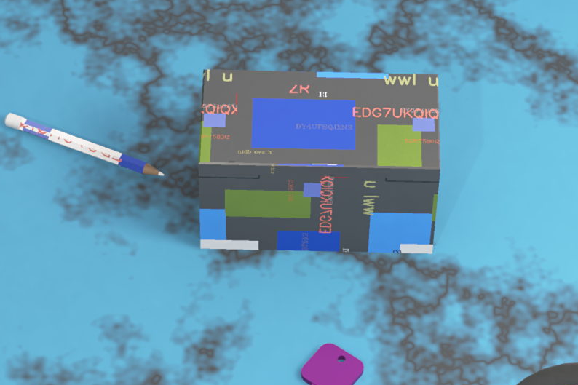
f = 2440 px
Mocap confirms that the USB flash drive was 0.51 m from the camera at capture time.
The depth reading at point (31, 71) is 1.33 m.
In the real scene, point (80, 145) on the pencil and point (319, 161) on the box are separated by 0.15 m, point to point.
